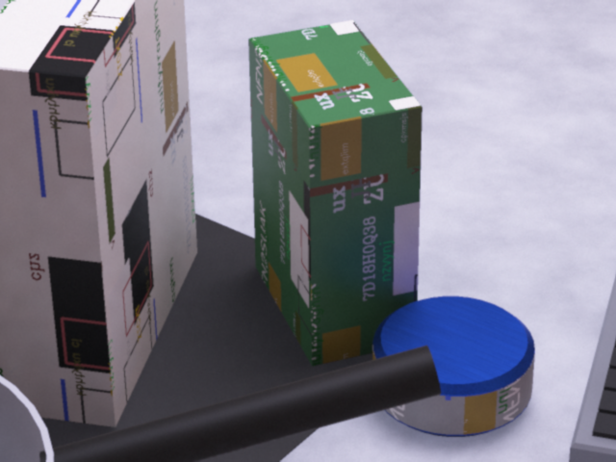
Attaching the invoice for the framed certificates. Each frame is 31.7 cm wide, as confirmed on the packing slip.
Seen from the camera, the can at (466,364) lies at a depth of 99.9 cm.
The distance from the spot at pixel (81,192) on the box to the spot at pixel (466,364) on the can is 22 cm.
